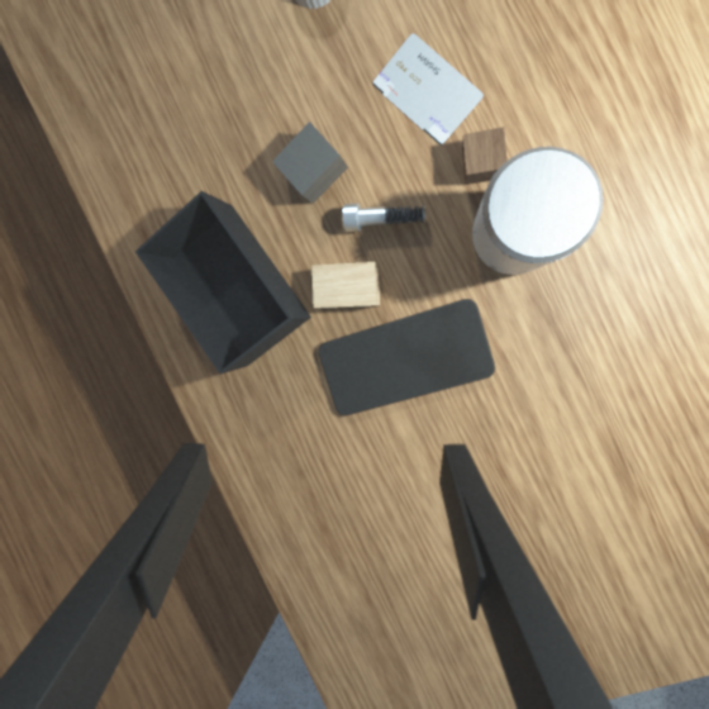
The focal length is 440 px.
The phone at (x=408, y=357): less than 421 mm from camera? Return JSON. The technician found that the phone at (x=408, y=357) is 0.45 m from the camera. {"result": false}
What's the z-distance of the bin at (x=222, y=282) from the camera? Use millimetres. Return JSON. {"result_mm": 488}
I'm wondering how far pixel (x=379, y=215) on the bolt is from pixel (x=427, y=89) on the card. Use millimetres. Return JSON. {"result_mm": 132}
